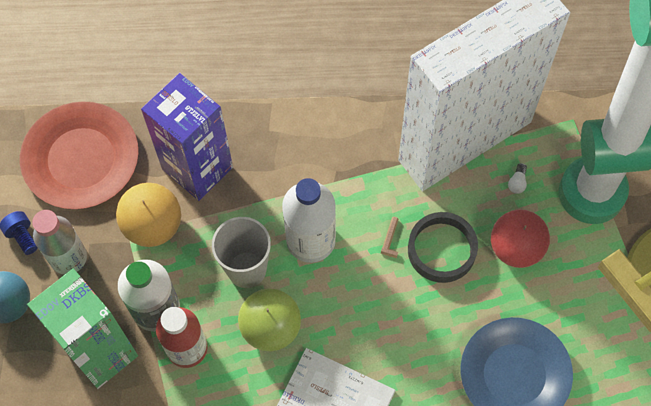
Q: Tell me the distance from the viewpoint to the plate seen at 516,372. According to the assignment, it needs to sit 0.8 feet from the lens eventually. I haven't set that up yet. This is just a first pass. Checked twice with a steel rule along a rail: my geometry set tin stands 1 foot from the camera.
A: Approximately 4.8 feet.
